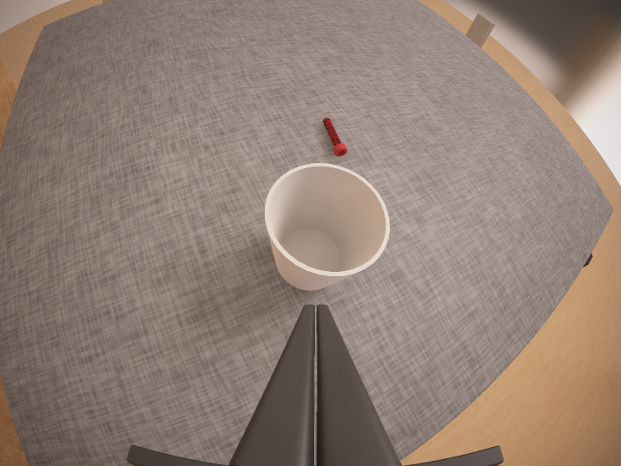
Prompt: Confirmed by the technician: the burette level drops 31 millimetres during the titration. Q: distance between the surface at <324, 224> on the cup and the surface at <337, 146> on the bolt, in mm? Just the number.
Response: 106

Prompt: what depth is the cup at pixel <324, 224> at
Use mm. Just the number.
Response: 282

